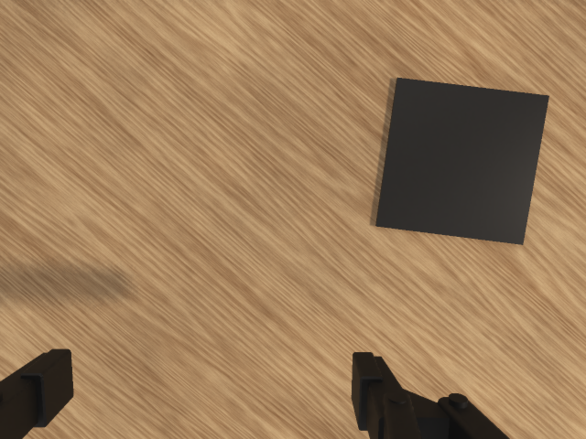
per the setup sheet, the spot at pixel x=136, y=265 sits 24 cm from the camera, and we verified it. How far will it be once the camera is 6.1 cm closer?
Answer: It works out to 17.9 cm.
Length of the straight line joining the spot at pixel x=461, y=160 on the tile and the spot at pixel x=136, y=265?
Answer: Straight line: 17.7 cm.
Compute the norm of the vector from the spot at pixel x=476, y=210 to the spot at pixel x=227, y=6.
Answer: I get 16.3 cm.
